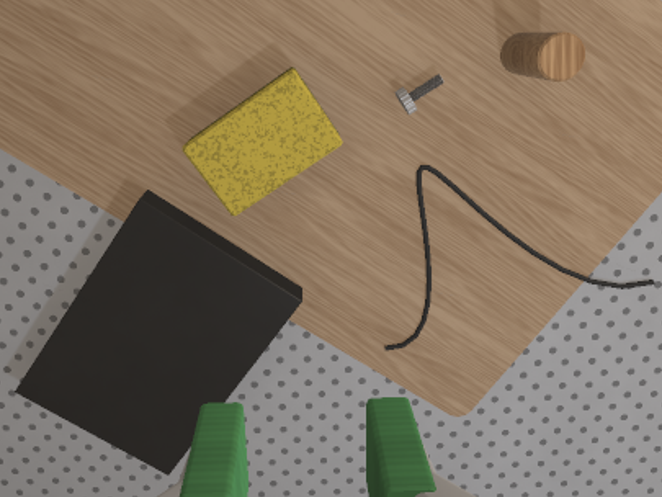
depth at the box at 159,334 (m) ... 0.432
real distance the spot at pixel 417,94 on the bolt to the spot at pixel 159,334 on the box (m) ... 0.259
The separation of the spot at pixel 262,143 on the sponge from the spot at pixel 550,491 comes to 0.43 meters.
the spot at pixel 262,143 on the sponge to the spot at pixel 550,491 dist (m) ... 0.43
